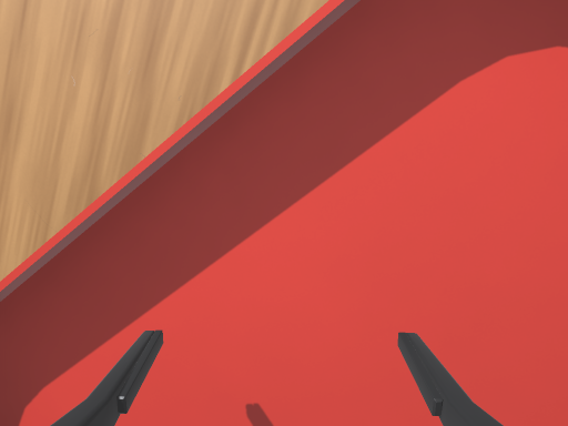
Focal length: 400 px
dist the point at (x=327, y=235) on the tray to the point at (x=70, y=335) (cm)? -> 11.3 cm.
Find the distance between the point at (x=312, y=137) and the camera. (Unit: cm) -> 13.6 cm.
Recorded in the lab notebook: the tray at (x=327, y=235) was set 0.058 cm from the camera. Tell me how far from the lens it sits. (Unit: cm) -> Roughly 14.5 cm. The 0.058 cm figure must have the wrong number or unit.
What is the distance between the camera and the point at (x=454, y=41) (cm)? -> 12.5 cm.
